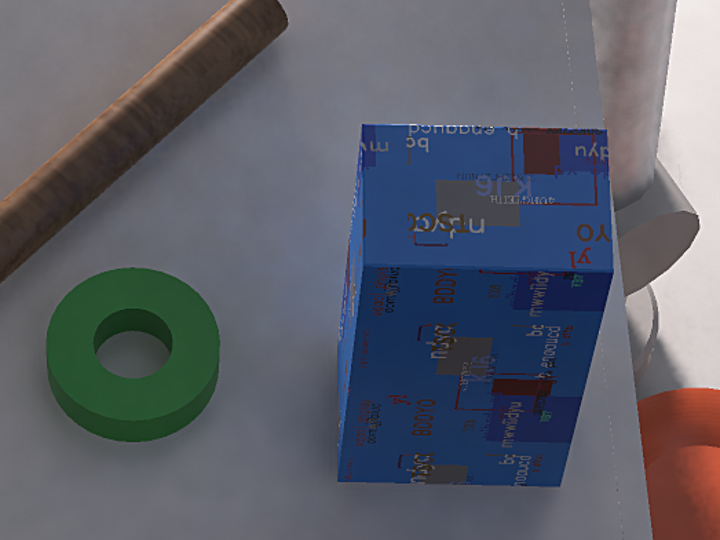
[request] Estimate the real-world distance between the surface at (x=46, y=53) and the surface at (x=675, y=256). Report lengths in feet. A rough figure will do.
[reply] 2 ft.
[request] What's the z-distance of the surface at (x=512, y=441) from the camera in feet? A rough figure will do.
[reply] 4 ft.
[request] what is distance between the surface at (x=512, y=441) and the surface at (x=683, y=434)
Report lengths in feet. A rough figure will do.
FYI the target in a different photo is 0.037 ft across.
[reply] 2 ft.
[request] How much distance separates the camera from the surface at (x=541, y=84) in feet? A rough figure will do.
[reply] 5 ft.
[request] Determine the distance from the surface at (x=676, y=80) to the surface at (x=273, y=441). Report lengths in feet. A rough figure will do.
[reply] 3 ft.
